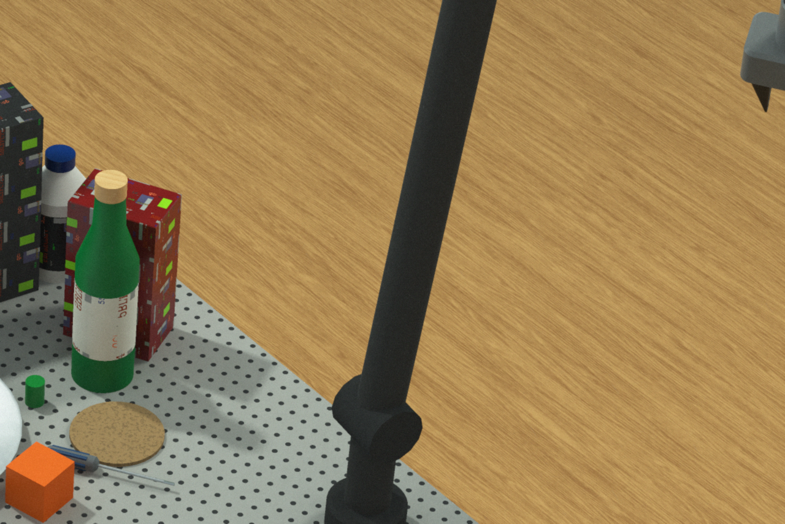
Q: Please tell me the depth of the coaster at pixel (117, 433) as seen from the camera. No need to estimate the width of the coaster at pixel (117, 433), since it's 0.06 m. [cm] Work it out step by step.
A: Actual span = 6.0 cm (your figure)
Endpoints: (69, 434), (164, 434)
Span in the image = 164 - 69 = 95 px
Focal length ≈ 3140 px
Distance from the camera = focal length · actual span / span in the image = 3140 · 6.0 / 95 = 198.3 cm
